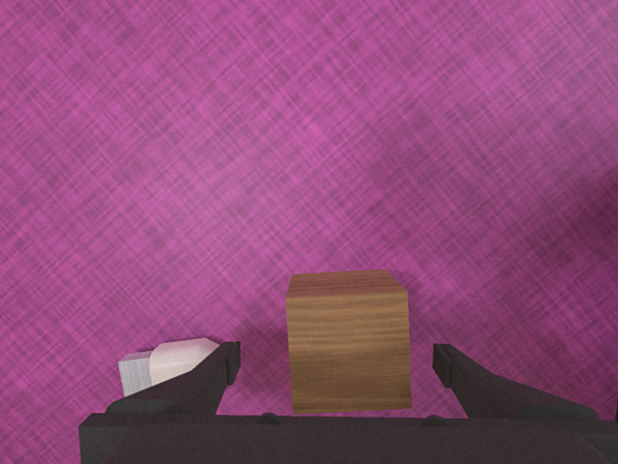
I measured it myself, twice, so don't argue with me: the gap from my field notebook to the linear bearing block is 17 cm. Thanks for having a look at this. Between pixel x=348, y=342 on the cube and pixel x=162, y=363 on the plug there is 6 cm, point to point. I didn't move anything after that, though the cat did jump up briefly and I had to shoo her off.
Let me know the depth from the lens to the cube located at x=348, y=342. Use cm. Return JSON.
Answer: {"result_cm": 10.2}
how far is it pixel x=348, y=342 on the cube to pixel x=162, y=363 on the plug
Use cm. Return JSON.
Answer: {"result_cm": 6}
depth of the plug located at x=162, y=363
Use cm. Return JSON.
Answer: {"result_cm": 12.2}
